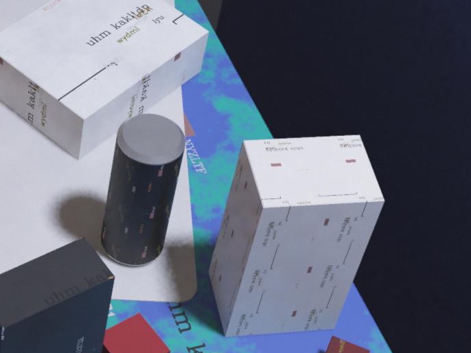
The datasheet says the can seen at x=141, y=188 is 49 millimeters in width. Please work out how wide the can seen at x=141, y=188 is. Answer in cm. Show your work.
Actual span = 4.9 cm (given)
So the width is 4.9 cm.
